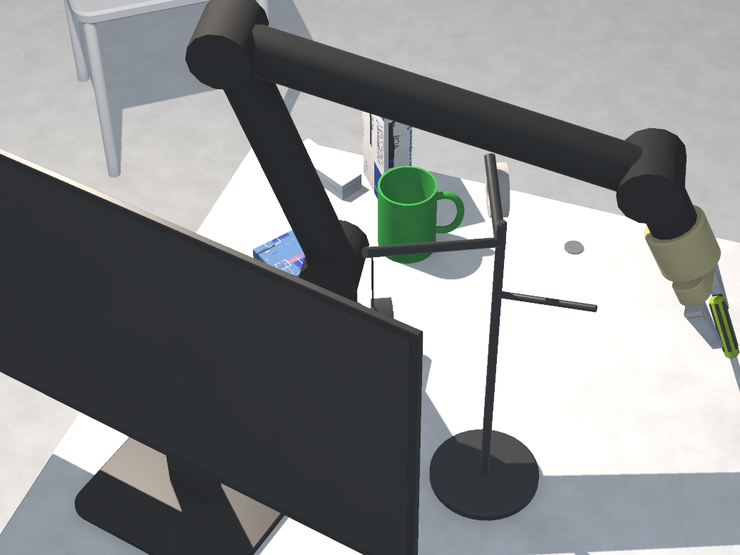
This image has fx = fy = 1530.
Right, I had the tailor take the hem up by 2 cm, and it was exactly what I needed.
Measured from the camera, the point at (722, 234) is 338 cm away.
